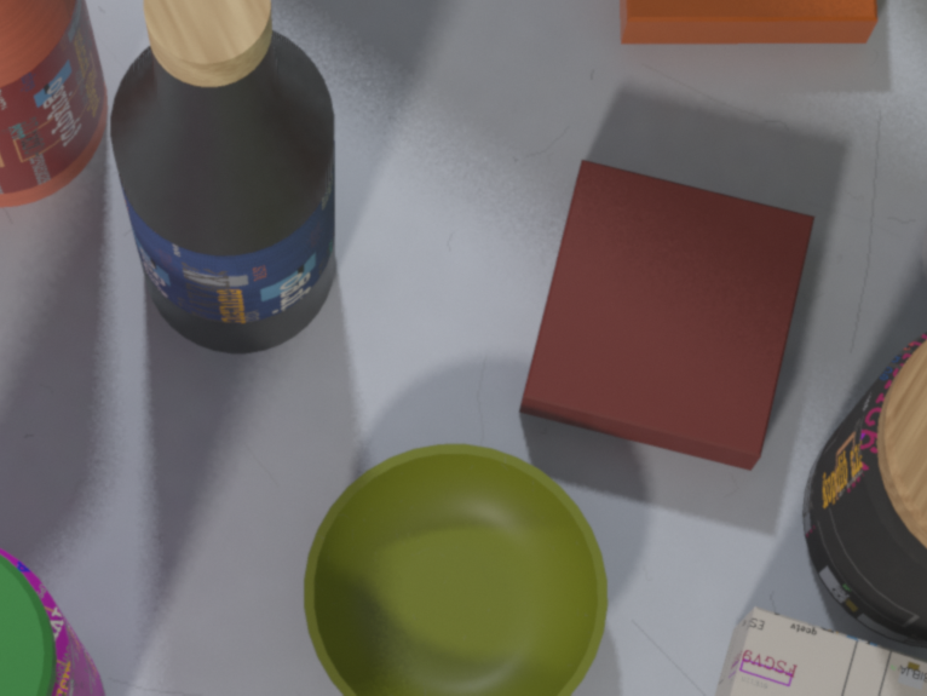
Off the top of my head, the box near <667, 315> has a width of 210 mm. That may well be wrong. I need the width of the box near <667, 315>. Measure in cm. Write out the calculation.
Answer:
Distance ≈ 86.9 cm
Endpoints: (549, 285), (785, 344)
Size in the image = √((785 - 549)² + (344 - 285)²) = 243 px
Focal length ≈ 2880 px
Real size = distance · size in the image / focal length = 86.9 · 243 / 2880 = 7.3 cm
